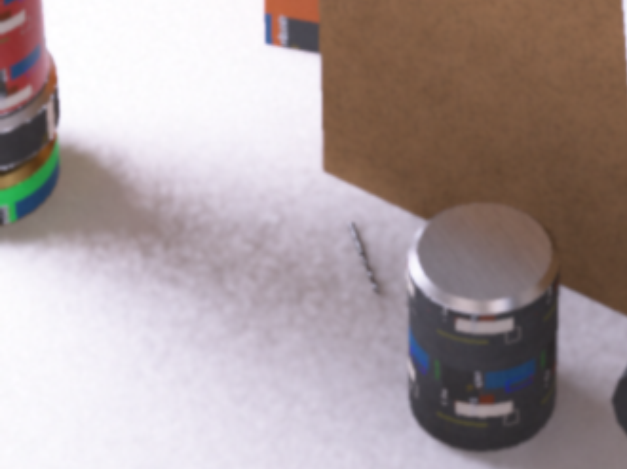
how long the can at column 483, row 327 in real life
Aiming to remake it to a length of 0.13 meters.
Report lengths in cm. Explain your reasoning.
Distance from the camera ≈ 225.8 cm
Opposite edges: (484, 204), (484, 450)
Span in the image = 450 - 204 = 246 px
Focal length ≈ 4580 px
Real span = distance from the camera * span in the image / focal length = 225.8 * 246 / 4580 = 12.1 cm
